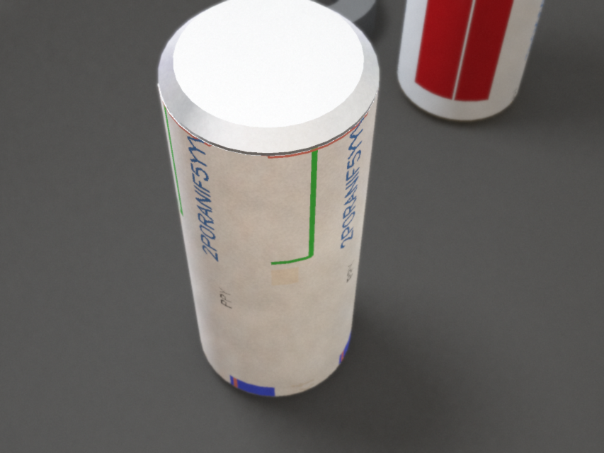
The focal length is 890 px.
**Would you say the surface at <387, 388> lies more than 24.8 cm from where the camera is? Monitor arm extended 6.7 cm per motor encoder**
yes

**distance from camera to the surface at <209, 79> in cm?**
20.6

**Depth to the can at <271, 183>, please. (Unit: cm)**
20.7

